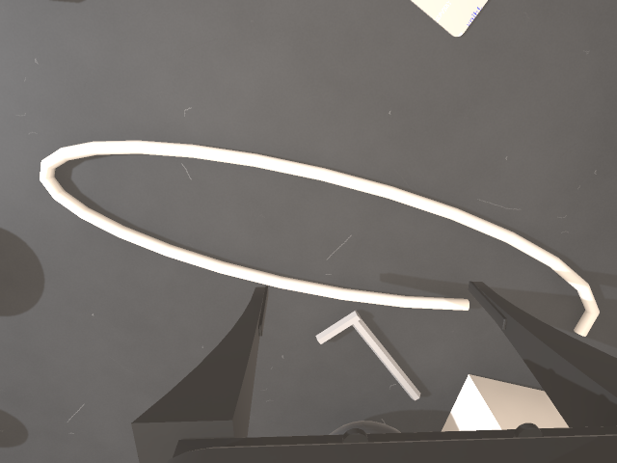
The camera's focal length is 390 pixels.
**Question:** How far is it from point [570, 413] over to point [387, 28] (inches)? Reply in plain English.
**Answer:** As the crow flies, point [570, 413] to point [387, 28] is 5.8 inches.

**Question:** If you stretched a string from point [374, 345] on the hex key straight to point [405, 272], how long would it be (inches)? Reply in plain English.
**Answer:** The distance from point [374, 345] on the hex key to point [405, 272] is 1.6 inches.

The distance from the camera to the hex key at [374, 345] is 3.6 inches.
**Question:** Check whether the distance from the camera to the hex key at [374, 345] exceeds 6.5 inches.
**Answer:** nope

